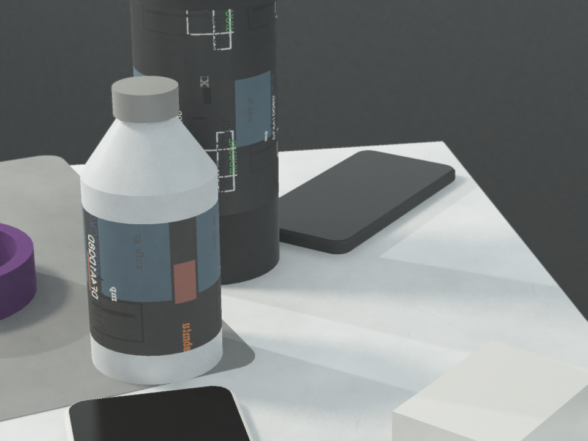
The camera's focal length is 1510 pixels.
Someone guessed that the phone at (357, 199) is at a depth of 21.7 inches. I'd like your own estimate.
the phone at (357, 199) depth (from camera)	35.5 inches
